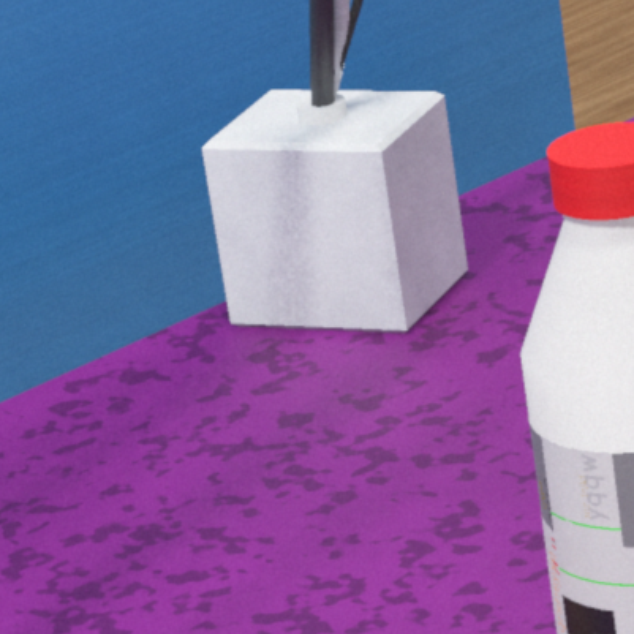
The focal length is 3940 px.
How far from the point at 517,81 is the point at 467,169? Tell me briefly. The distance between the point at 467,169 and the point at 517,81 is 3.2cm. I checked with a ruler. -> 3.2cm, going by the figure you gave.
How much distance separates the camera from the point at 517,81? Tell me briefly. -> The camera is 120.4cm from the point at 517,81.
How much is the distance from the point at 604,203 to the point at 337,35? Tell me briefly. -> It comes to 29.3cm.
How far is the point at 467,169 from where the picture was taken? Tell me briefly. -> That's 119.7cm.
